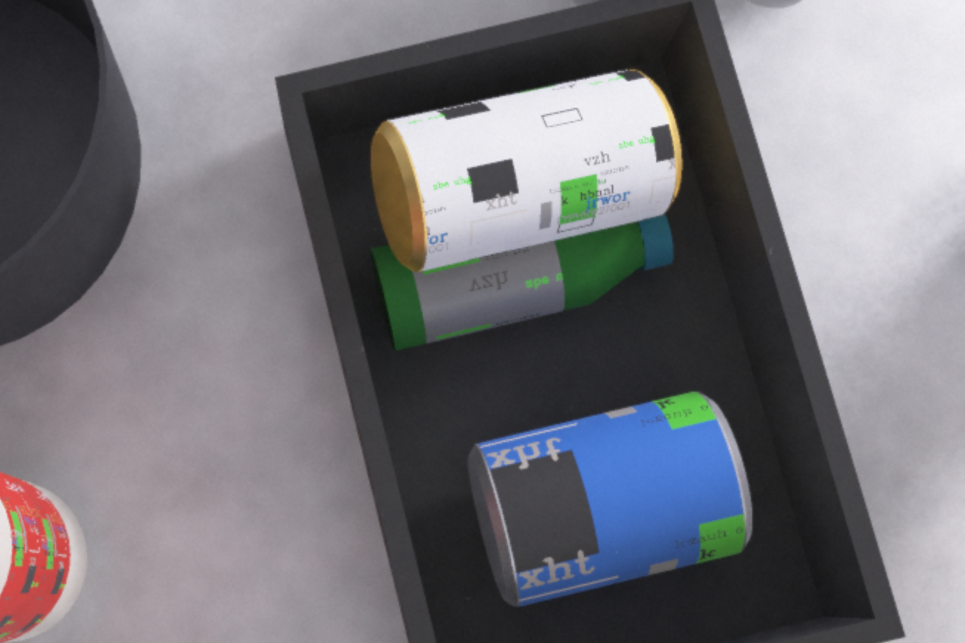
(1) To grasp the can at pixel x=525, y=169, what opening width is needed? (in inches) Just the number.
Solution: 2.5
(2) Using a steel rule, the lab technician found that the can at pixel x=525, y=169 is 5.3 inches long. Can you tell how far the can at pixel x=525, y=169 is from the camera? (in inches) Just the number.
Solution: 24.8
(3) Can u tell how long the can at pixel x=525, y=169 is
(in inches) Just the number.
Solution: 5.3
